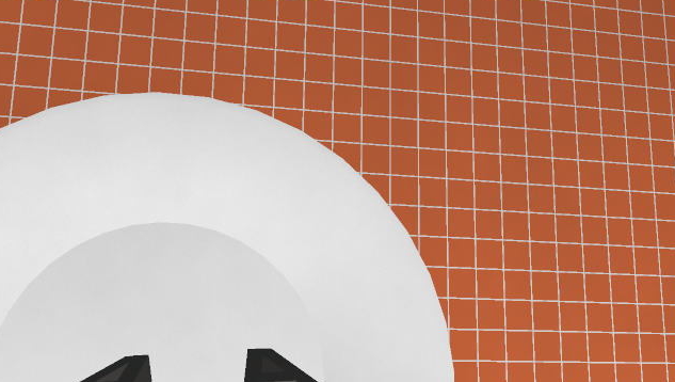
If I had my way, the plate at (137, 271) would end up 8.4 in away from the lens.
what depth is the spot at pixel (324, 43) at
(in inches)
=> Around 8.7 in
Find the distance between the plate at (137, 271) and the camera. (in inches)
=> Around 7.3 in
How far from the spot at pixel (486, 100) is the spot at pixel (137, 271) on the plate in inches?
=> Around 5.8 in
